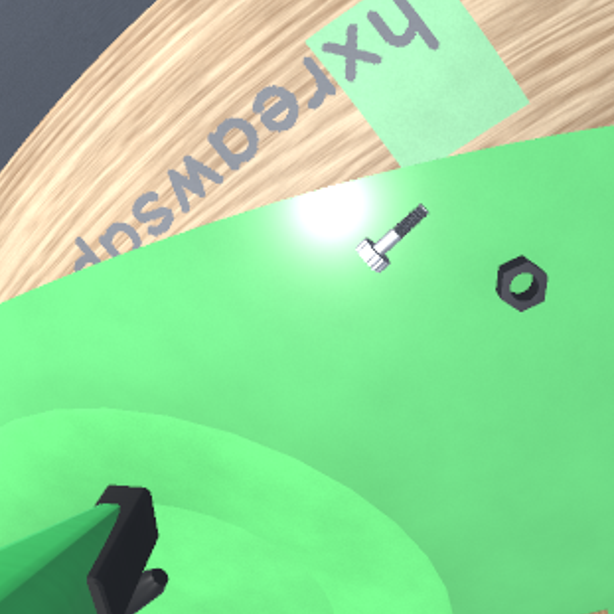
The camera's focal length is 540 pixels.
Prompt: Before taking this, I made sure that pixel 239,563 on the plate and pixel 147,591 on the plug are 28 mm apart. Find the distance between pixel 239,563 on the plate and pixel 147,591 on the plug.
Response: 28 mm

